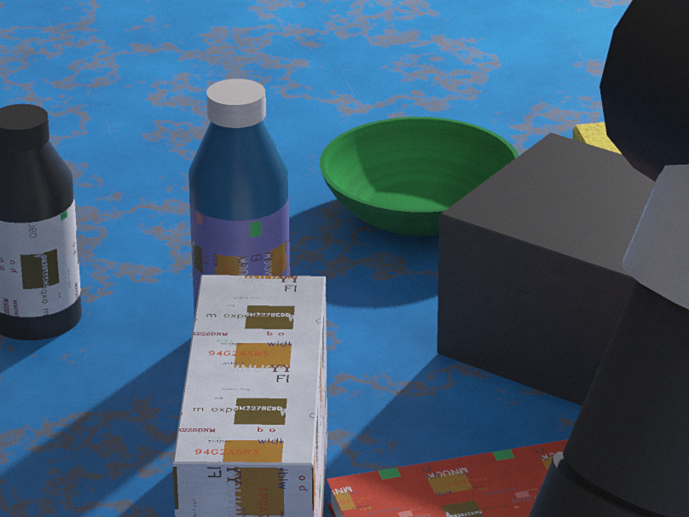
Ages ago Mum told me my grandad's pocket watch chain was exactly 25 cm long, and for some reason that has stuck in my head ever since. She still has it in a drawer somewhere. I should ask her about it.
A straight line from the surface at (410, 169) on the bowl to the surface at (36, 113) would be 28 cm long.
